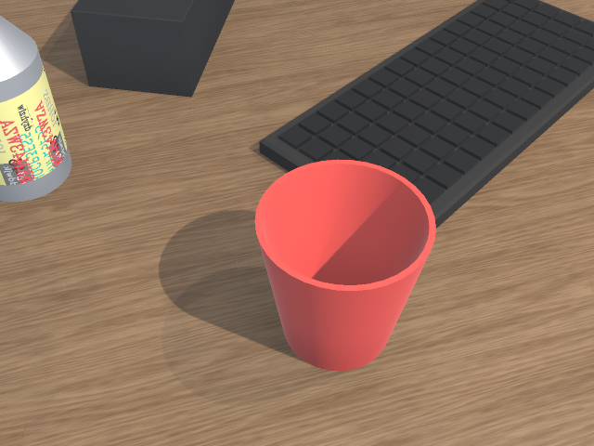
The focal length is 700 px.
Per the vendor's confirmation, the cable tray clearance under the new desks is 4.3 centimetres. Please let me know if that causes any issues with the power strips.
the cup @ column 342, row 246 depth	38 centimetres
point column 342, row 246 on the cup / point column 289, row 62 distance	23 centimetres
